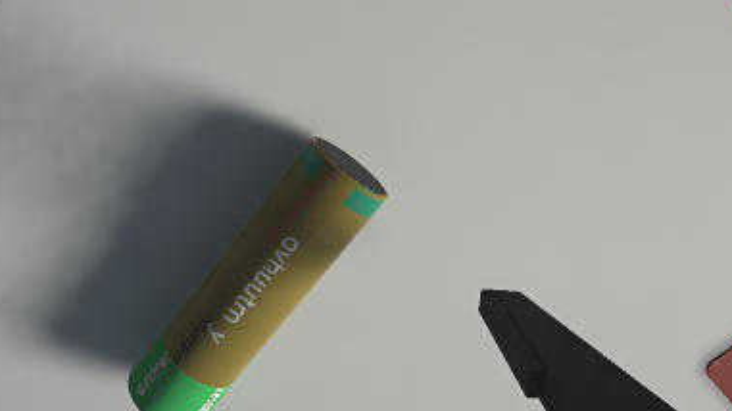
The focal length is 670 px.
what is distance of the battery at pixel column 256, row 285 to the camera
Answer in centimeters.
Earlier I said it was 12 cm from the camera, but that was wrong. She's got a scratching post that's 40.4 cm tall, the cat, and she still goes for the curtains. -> 12.4 cm
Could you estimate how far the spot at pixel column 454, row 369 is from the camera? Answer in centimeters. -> 15.6 cm
